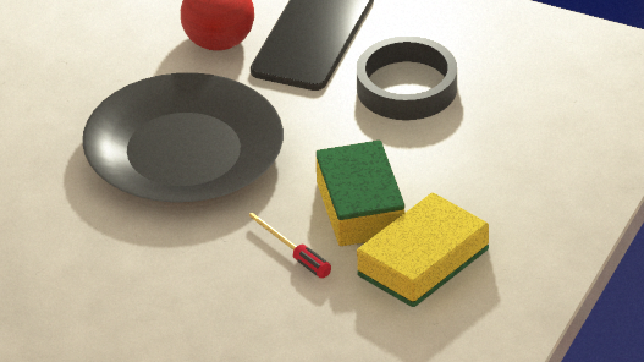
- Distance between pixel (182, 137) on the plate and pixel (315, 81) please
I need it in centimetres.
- 14 cm
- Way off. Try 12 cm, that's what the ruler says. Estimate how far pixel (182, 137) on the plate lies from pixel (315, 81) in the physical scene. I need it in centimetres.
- 12 cm
